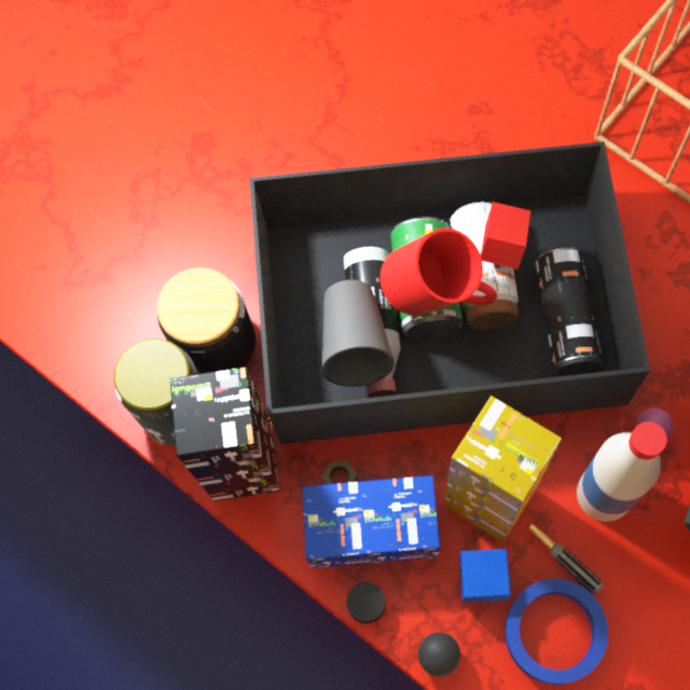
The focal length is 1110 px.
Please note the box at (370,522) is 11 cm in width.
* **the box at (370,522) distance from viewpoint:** 148.8 cm.
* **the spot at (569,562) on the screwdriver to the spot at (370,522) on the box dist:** 28.7 cm.
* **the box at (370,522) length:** 17.7 cm.
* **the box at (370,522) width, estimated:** 11 cm.
